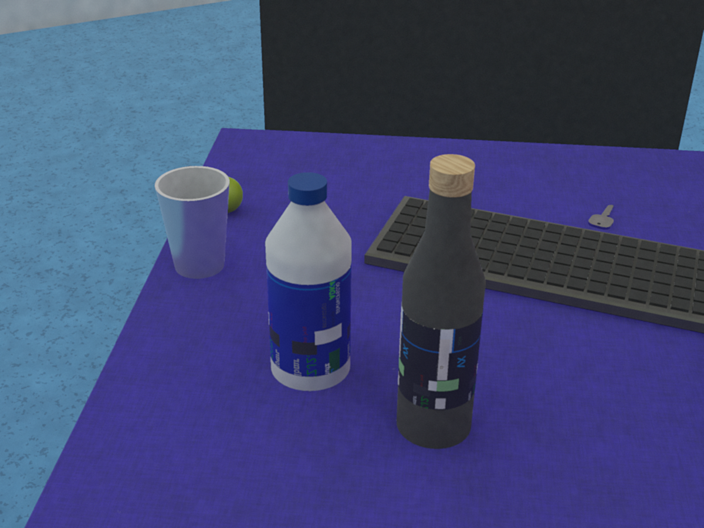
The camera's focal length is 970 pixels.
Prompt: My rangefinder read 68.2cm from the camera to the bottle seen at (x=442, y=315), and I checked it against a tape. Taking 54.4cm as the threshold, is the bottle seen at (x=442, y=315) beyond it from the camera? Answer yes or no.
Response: yes

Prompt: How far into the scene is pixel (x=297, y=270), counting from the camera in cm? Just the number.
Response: 74.4

